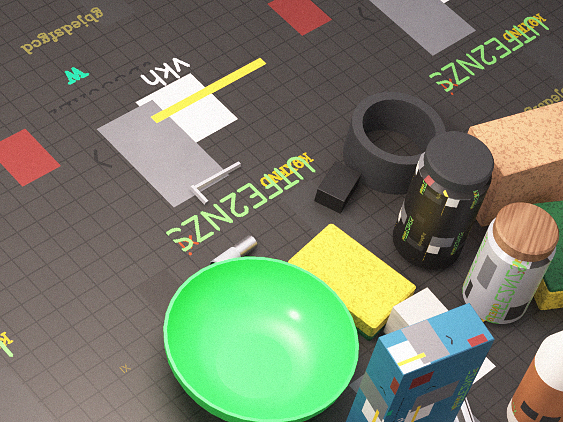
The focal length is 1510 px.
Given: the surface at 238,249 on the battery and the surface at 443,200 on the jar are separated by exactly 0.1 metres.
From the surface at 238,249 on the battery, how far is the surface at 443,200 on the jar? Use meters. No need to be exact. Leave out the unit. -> 0.1
